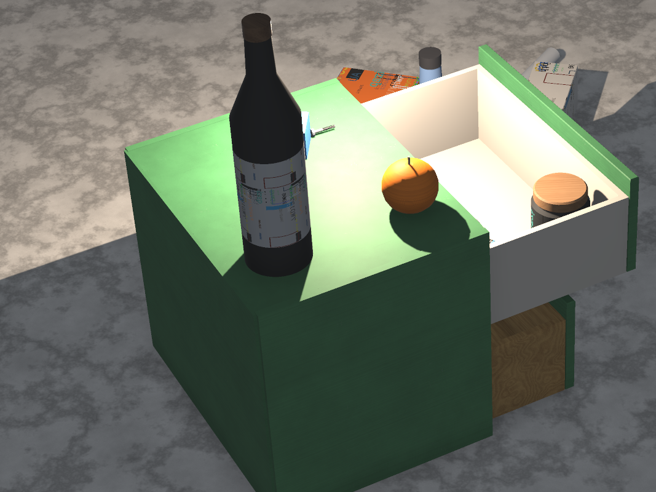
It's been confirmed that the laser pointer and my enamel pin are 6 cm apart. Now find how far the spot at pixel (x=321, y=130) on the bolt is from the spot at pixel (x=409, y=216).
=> About 20 cm apart.
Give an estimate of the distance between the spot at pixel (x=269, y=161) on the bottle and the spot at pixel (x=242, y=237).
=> It's about 13 cm.
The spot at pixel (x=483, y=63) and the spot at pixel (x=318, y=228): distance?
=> Close to 43 cm.
